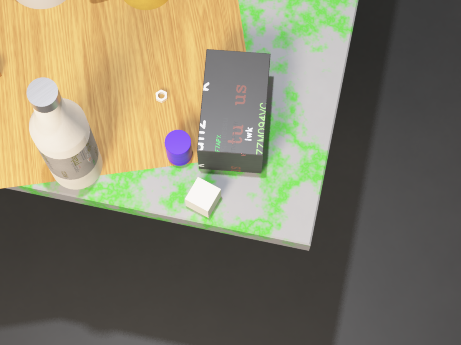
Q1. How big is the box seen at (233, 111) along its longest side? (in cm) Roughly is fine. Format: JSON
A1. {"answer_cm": 14}

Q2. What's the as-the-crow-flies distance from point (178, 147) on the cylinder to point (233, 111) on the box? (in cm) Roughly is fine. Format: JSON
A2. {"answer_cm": 7}

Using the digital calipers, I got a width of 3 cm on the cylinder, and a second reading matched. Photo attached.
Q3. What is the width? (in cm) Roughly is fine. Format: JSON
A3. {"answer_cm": 3}

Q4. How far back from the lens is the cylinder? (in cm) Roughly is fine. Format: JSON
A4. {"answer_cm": 122}

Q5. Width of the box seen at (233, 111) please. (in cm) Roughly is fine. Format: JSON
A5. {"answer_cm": 8}

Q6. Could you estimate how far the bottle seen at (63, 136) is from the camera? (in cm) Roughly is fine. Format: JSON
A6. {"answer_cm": 110}

